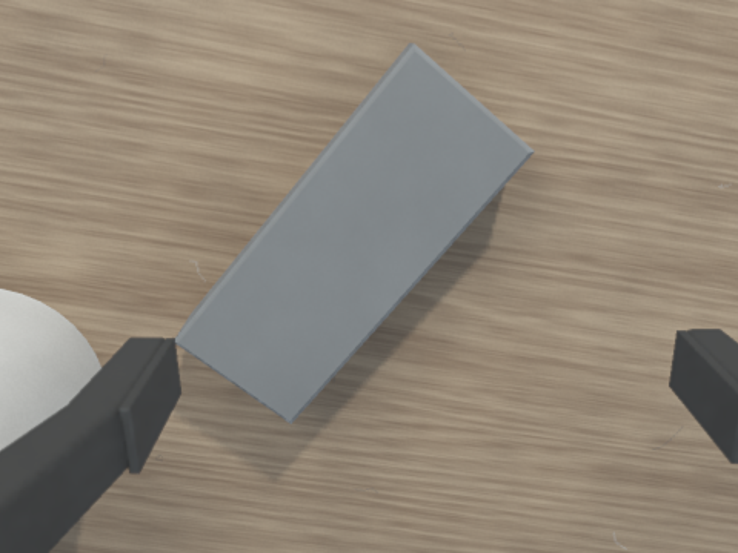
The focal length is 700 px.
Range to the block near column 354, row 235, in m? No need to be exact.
The block near column 354, row 235 has a depth from the camera of 0.21 m.
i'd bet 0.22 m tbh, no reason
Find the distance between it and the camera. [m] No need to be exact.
The camera sees the block near column 354, row 235 at a depth of 0.21 m.
